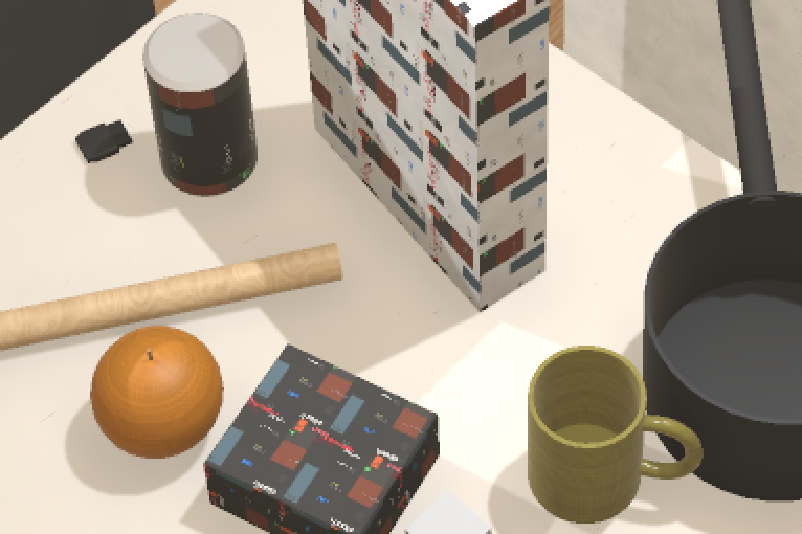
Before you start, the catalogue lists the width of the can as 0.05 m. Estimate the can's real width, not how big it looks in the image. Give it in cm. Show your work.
Physical size = 5.0 cm (from the question)
Answer: 5.0 cm
